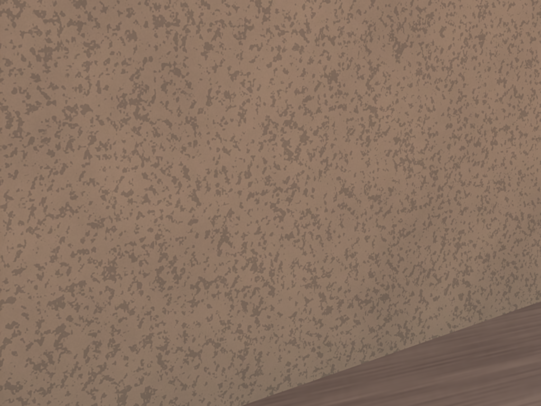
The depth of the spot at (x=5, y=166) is 36 cm.
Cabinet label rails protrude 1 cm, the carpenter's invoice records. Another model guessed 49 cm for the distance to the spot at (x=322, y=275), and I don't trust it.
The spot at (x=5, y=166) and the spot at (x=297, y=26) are 14 cm apart.
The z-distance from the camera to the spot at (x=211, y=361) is 44 cm.
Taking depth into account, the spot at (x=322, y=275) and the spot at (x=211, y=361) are 7 cm apart.
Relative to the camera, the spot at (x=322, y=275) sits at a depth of 48 cm.
